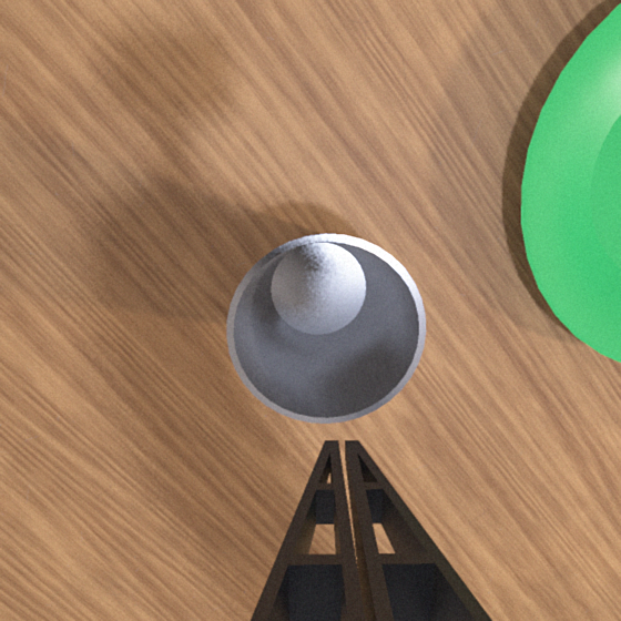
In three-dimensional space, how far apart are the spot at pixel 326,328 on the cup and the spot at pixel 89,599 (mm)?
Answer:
261 mm
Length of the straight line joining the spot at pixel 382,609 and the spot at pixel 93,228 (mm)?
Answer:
269 mm
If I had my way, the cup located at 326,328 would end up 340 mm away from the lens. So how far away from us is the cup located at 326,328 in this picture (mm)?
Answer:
313 mm
